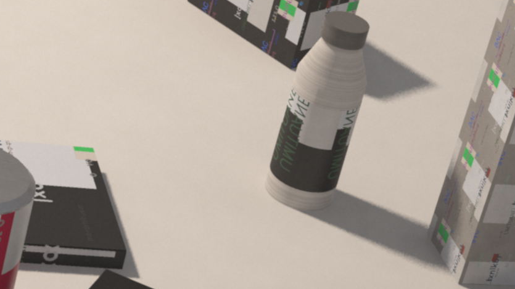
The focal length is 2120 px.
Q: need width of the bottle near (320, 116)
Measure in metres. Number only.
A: 0.05
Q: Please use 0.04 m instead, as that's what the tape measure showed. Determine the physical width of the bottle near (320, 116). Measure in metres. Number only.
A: 0.04
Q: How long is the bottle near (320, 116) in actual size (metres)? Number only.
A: 0.12
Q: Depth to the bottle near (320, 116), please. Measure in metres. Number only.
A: 1.18
